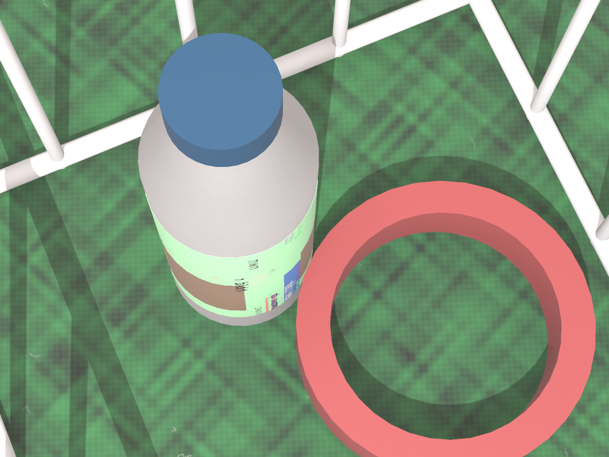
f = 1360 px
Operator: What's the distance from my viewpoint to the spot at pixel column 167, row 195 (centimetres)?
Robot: approximately 35.9 cm
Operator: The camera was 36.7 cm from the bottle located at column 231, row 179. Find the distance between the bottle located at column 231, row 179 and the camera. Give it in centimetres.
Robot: 36.7 cm
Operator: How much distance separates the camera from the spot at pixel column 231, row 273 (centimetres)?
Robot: approximately 42.5 cm
